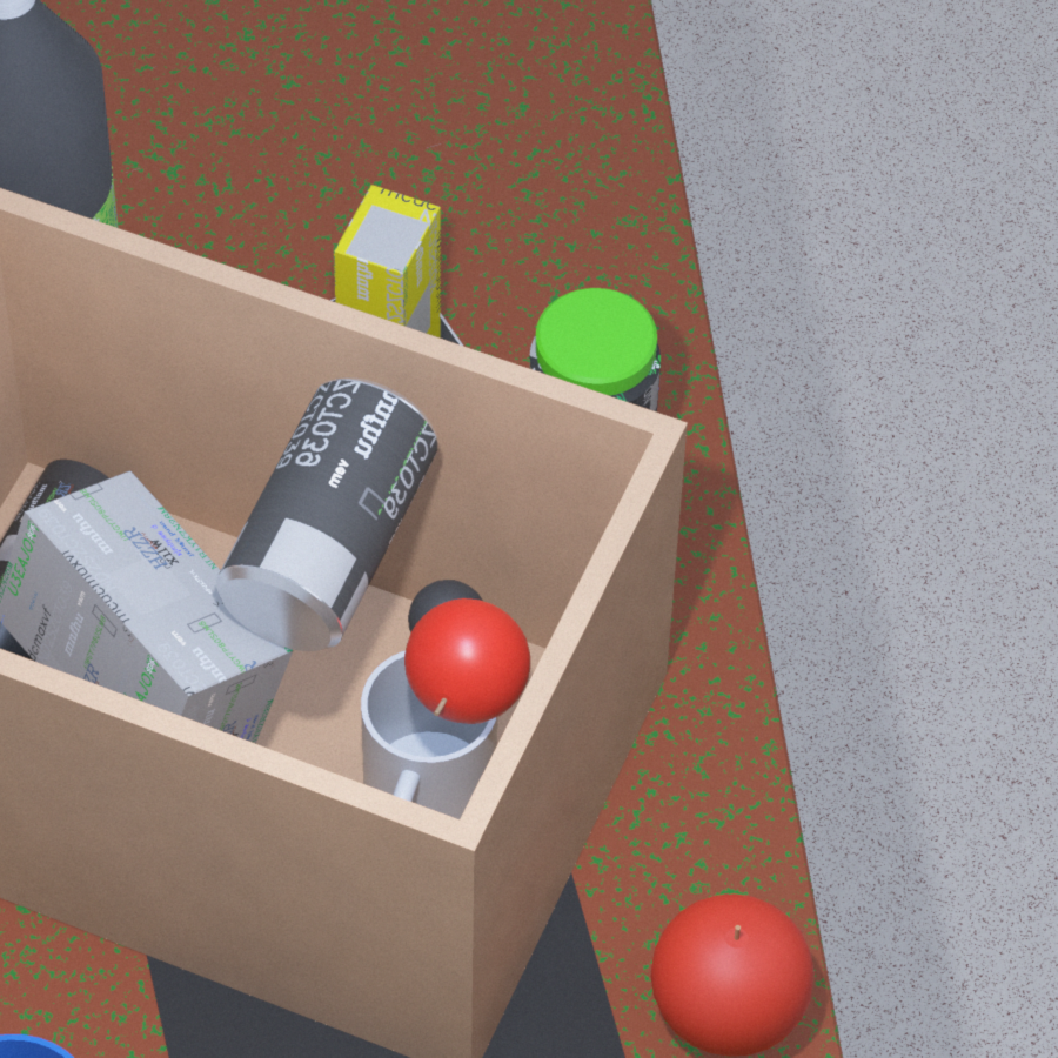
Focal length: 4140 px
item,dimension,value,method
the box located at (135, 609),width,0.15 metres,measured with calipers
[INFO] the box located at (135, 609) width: 0.15 metres
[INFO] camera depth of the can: 2.38 metres
